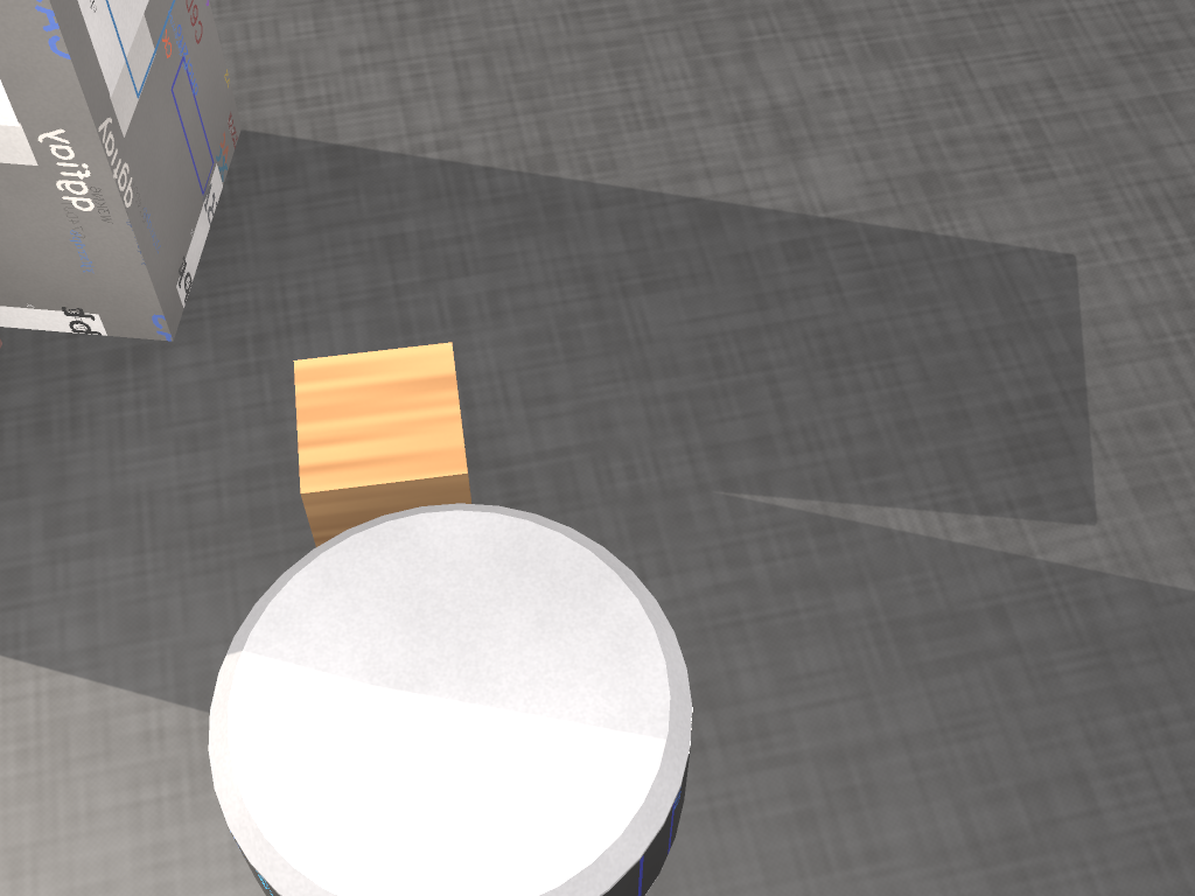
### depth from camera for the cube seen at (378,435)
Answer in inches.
12.3 inches

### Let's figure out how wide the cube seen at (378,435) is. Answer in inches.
1.3 inches

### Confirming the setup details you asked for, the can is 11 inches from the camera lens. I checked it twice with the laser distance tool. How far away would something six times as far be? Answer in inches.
66 inches

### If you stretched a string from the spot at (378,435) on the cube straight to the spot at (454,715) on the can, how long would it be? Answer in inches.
2.5 inches

